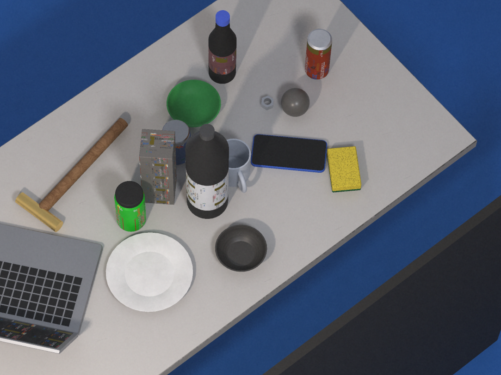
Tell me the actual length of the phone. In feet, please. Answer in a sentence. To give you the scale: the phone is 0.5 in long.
It looks closer to 0.5ft, so I'd double-check that 0.5 in.
